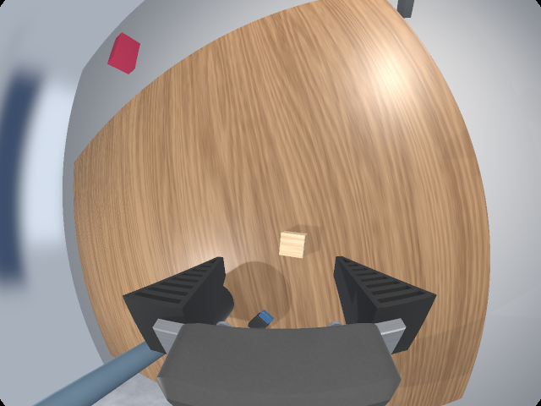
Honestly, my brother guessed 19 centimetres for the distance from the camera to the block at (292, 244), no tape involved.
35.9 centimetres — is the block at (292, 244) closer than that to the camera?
Yes
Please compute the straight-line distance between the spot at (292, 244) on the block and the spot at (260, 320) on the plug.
Just about 12.2 centimetres.
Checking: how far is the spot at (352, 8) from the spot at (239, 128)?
I'd say 29.5 centimetres.
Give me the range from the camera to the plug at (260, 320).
25.6 centimetres, roughly.
